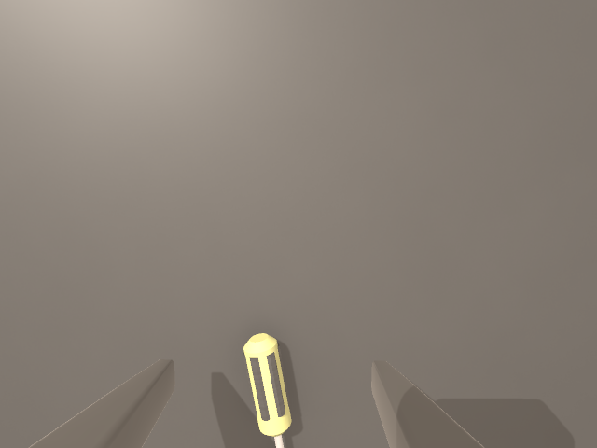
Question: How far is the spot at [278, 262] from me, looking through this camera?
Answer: 0.146m.

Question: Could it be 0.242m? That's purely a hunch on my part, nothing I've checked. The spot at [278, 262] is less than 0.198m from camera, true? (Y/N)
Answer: Y.

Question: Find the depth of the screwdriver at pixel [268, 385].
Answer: 0.137m.

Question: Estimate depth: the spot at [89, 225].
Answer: 0.141m.

